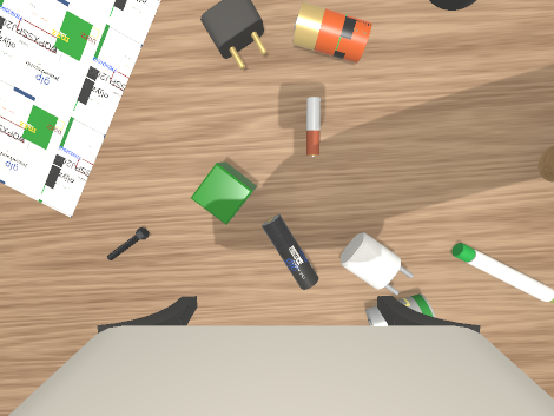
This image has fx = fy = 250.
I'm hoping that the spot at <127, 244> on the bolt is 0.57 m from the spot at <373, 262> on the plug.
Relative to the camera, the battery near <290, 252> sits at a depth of 0.207 m.
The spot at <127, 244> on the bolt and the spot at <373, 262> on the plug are 0.205 m apart.
